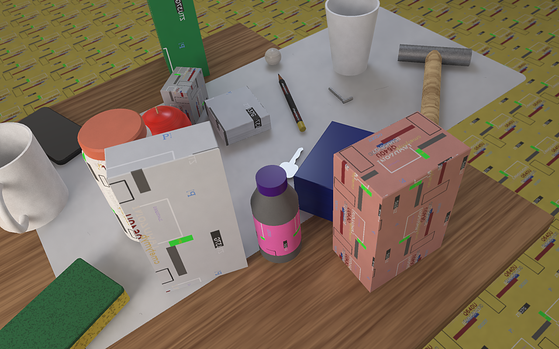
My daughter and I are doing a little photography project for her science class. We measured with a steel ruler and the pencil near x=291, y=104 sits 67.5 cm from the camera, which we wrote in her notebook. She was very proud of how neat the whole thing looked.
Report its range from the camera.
That's 67.5 cm.
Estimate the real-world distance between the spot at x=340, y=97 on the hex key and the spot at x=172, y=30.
Straight line: 27.4 cm.
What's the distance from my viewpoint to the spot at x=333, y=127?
It's 55.8 cm away.
